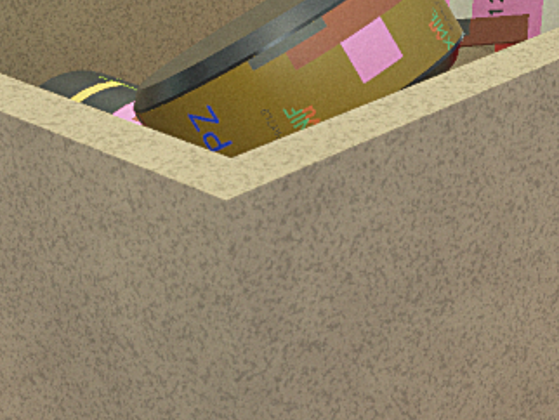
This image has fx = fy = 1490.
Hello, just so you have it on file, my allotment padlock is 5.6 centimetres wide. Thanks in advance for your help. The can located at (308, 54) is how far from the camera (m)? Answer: 0.349m.
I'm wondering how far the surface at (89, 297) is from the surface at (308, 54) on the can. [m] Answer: 0.081m.
